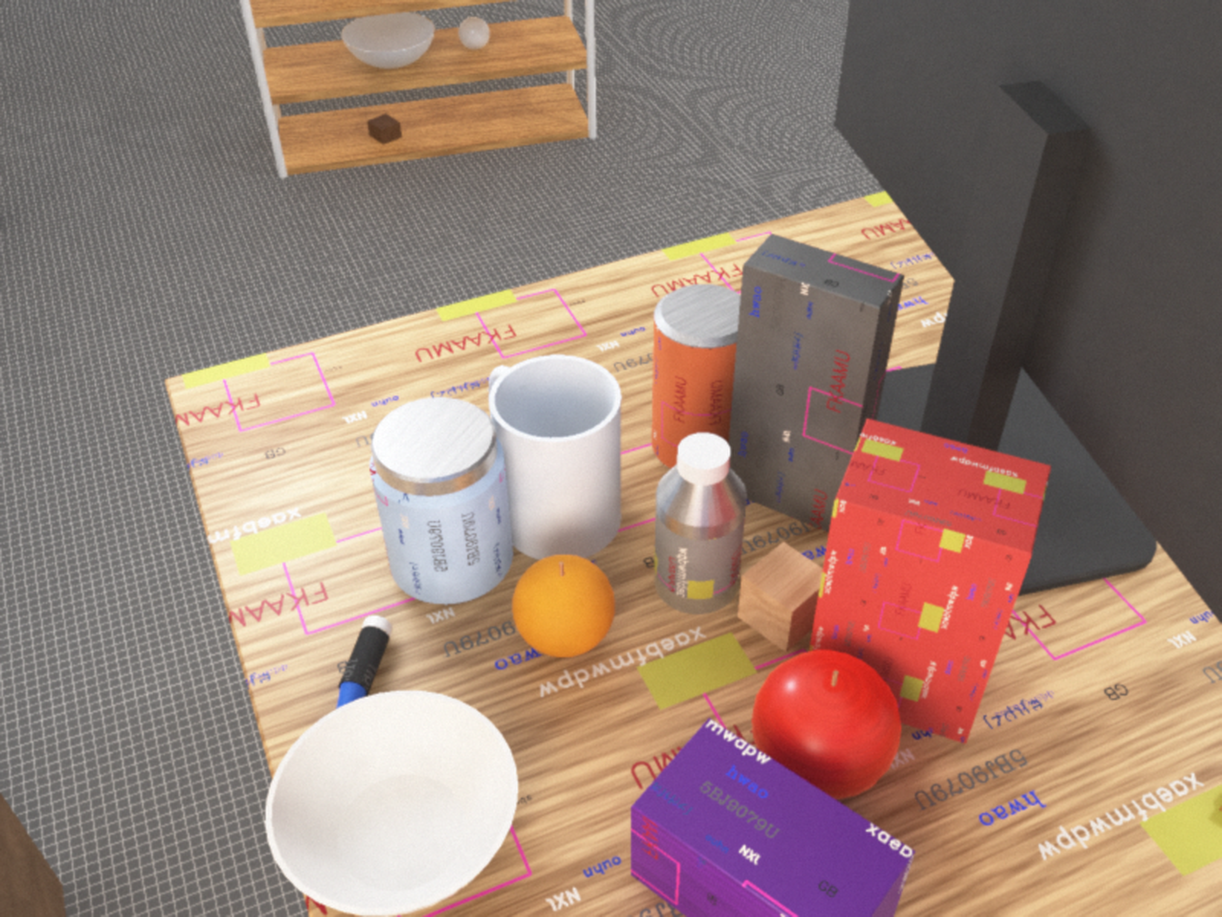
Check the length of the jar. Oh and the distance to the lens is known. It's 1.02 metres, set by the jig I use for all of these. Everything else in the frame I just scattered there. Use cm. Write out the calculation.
Depth ≈ 102.0 cm (from the question)
Edge pixels: (424, 399), (464, 601)
Apparent size = √((464 − 424)² + (601 − 399)²) = 206 px
Focal length ≈ 1210 px
Real size = depth × apparent size / focal length = 102.0 × 206 / 1210 = 17.4 cm
